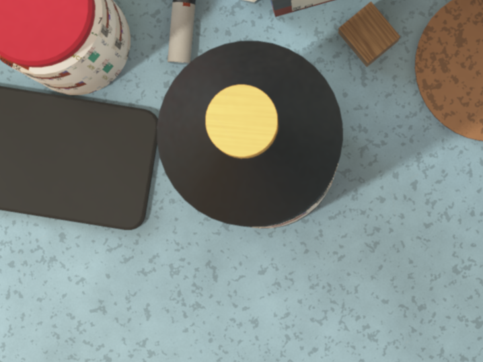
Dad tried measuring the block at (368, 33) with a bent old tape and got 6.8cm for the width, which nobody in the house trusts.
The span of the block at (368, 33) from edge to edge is 2.8cm.
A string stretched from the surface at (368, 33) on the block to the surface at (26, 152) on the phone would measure 22.6cm.
